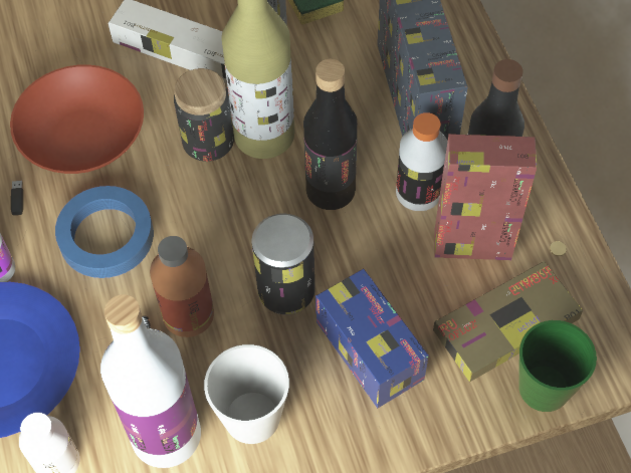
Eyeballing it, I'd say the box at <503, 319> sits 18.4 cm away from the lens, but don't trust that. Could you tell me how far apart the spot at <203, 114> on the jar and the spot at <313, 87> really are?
Somewhere around 19.4 cm.
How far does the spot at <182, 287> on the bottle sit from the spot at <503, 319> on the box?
Around 35.9 cm, point to point.
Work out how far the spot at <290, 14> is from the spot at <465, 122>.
Straight line: 28.4 cm.
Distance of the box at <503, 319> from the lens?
Its depth is about 128.9 cm.
